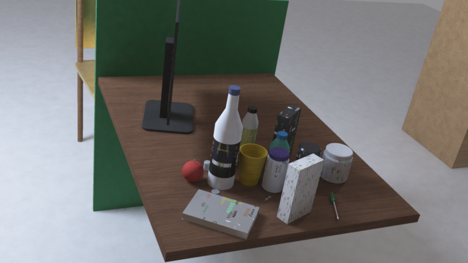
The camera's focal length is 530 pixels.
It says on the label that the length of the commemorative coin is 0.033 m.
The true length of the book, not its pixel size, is 0.18 m.
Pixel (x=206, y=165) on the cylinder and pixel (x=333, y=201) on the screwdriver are 0.38 m apart.
